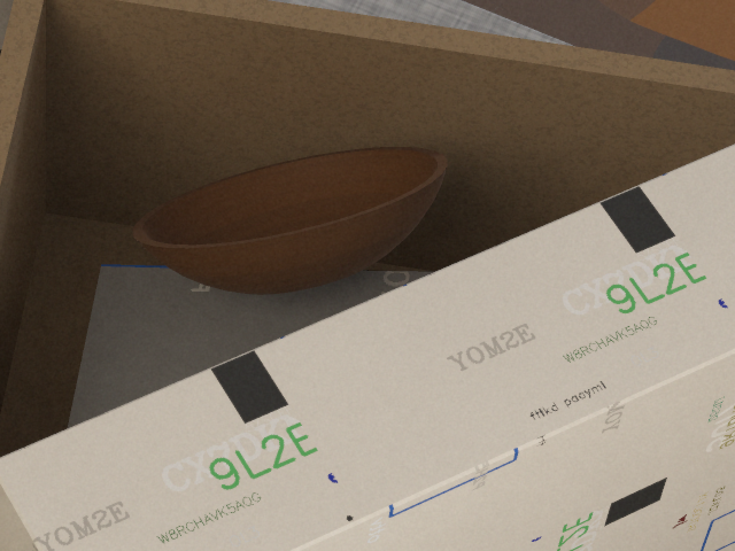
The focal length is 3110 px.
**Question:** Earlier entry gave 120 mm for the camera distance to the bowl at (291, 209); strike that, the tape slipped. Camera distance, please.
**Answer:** Roughly 968 mm.

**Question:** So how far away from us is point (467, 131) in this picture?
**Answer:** Roughly 976 mm.

